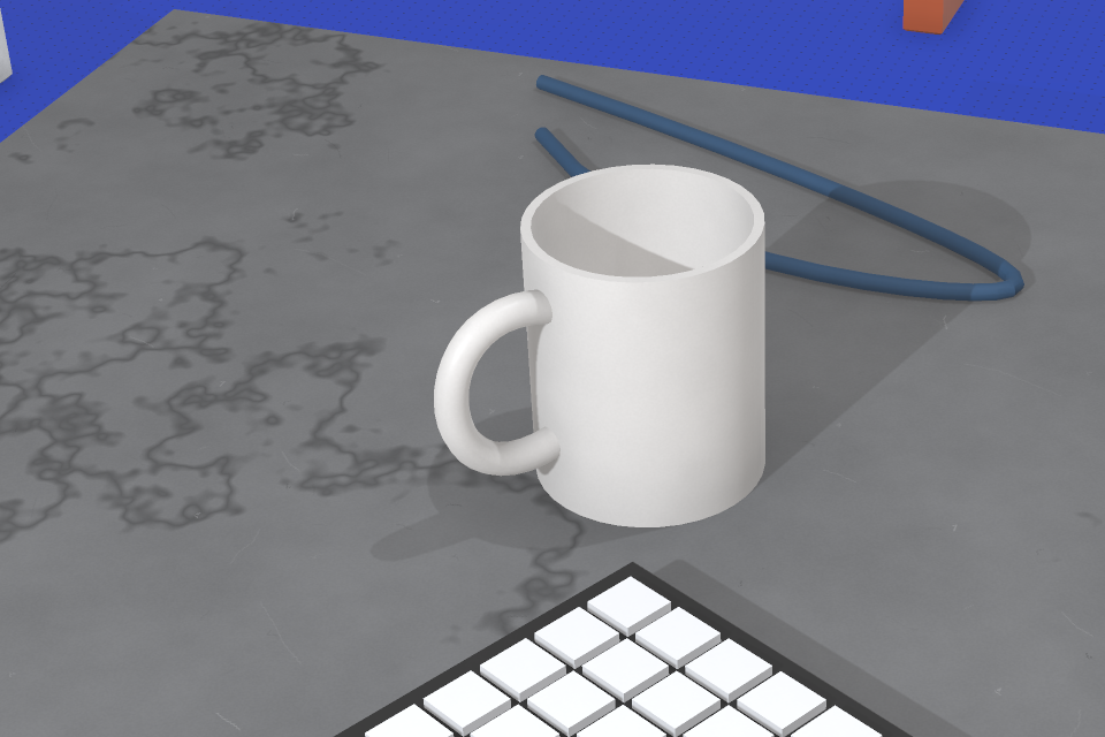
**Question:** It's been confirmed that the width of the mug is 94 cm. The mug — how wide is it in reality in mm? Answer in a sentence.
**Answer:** That 94 cm doesn't fit this picture. I'd estimate 94mm.

